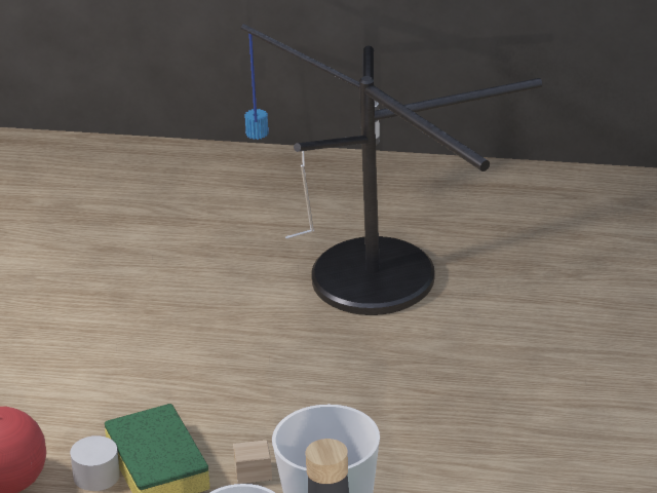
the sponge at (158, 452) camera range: 2.22 m
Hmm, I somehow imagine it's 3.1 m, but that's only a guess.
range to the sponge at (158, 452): 2.22 m
